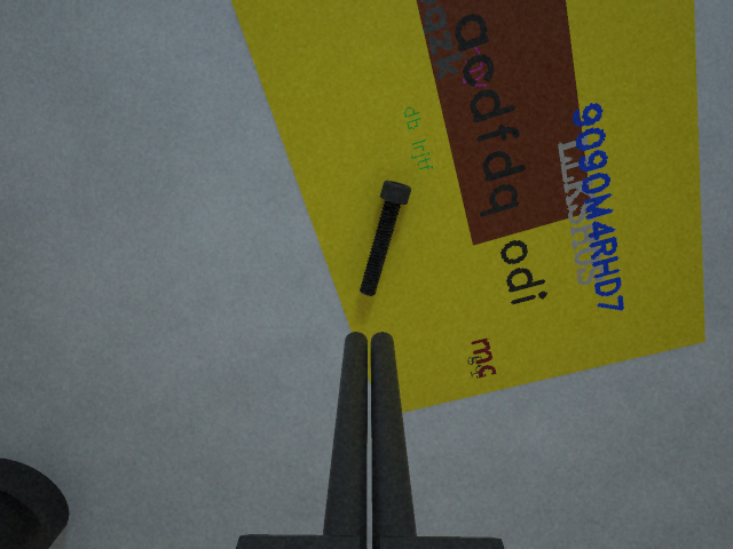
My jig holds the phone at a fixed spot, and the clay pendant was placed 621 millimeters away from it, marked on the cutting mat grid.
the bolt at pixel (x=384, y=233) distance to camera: 217 millimeters.
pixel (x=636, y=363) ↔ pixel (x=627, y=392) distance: 23 millimeters.
